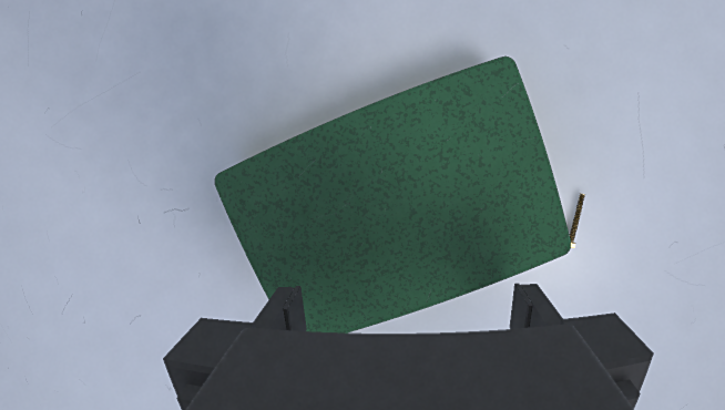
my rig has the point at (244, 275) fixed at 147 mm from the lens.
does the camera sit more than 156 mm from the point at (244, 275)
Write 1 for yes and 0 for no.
0

